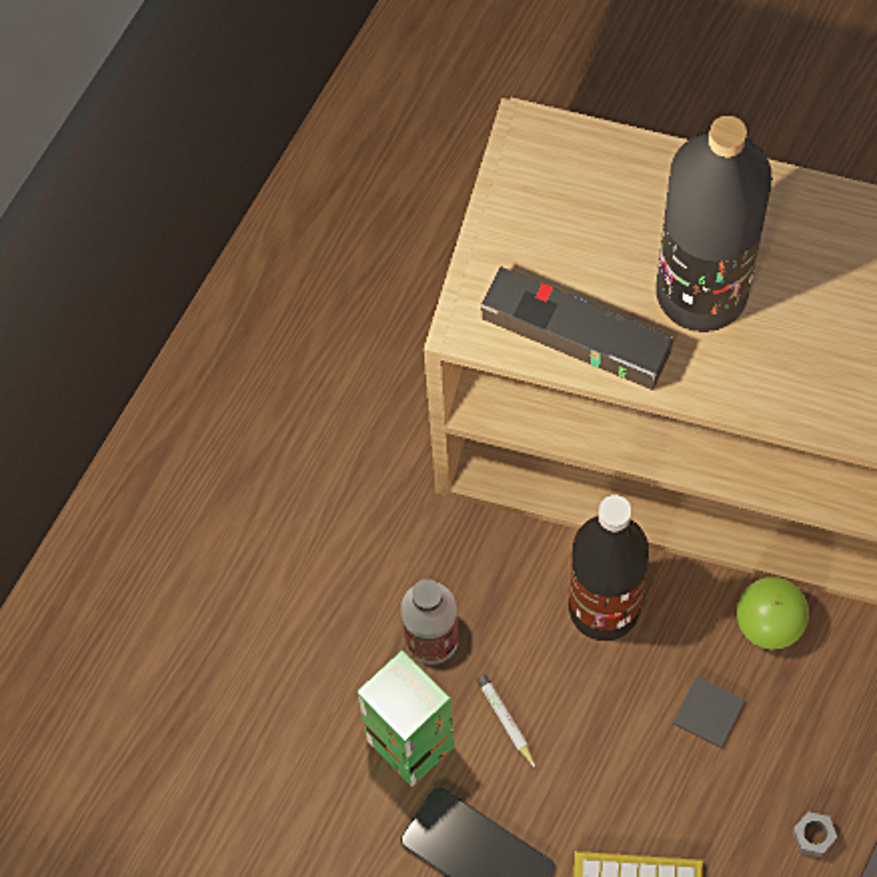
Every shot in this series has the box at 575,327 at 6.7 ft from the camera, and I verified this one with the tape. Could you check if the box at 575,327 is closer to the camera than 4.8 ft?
No.
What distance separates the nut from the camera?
The depth is 7.4 ft.
